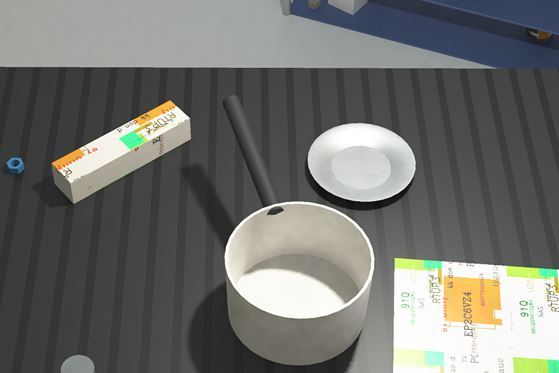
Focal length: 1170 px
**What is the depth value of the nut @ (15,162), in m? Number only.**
1.55

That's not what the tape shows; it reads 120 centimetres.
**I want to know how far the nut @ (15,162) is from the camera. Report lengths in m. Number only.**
1.2

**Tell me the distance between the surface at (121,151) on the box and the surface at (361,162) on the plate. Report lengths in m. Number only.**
0.25

